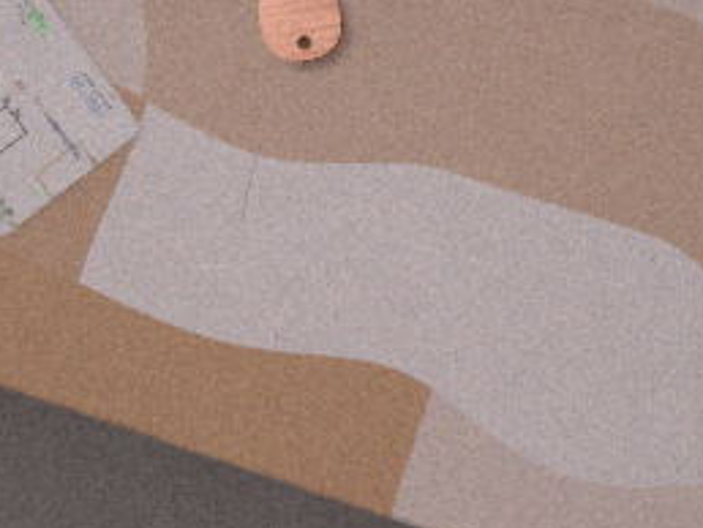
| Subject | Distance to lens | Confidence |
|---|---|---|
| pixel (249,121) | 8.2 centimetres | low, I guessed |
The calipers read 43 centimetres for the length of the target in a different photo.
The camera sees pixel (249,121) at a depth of 29.3 centimetres.
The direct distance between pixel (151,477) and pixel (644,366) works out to 108.3 centimetres.
